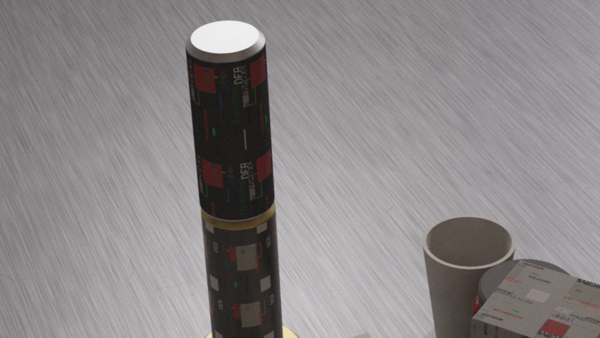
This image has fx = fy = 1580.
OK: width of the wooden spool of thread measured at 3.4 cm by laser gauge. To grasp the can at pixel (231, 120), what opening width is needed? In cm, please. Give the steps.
Depth: about 106.7 cm
Edge pixels: (192, 124), (269, 119)
Size in the image = sqrt((269 - 192)^2 + (124 - 119)^2) = 77 px
Real size = depth * size in the image / focal length = 106.7 * 77 / 1580 = 5.2 cm
